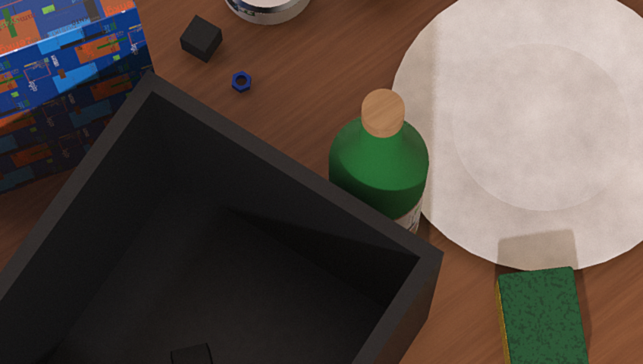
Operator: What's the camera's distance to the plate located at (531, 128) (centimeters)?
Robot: 145 centimetres
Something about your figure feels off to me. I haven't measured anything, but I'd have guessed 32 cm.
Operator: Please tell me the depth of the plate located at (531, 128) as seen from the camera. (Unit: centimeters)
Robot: 145 centimetres
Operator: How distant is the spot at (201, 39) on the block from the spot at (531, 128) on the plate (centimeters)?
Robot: 30 centimetres
